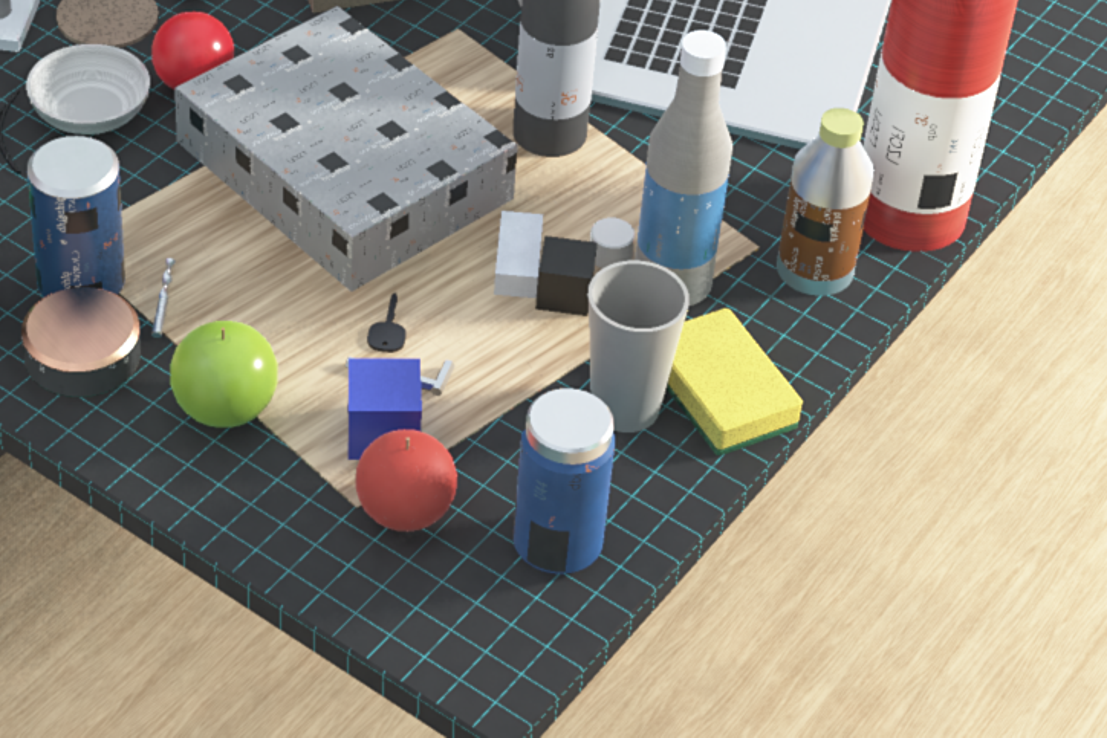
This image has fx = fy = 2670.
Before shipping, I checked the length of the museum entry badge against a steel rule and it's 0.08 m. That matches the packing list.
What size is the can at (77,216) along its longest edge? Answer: 0.11 m
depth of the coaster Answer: 2.24 m
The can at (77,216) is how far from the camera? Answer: 1.91 m
